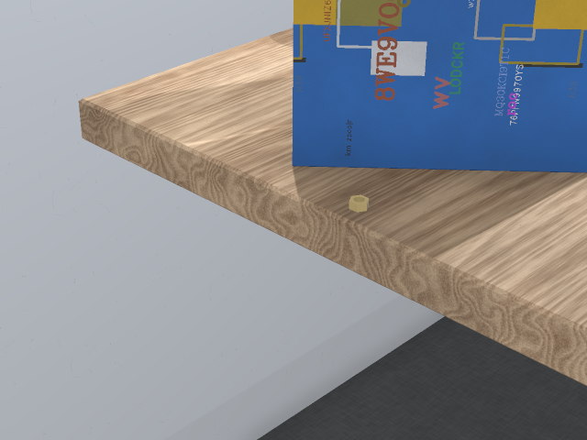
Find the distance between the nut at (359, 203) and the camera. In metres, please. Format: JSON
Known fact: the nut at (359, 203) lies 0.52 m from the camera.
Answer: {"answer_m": 0.52}
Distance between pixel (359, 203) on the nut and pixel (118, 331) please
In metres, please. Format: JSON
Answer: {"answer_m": 0.598}
